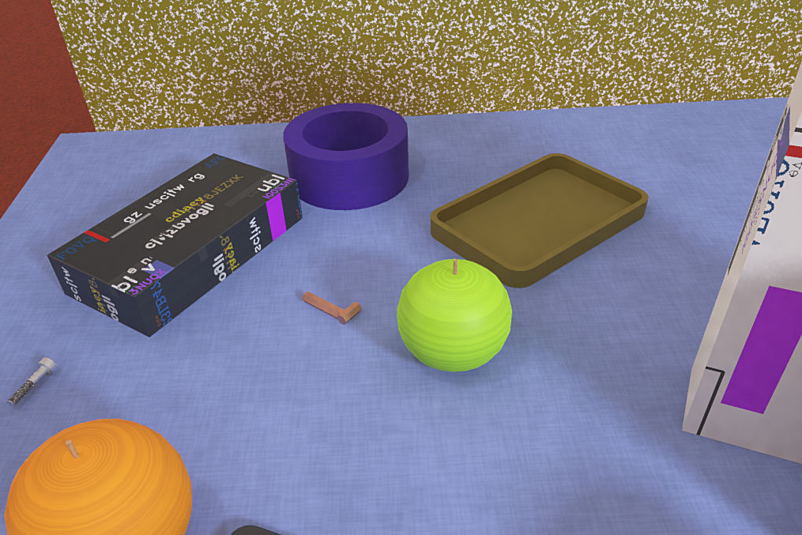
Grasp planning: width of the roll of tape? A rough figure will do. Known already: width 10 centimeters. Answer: The answer is 10 centimeters.
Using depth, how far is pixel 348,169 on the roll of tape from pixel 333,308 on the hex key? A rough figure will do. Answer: Straight line: 14 centimeters.
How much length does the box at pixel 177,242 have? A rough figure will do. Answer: 18 centimeters.
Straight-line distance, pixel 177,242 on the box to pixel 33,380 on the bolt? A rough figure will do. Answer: It comes to 13 centimeters.
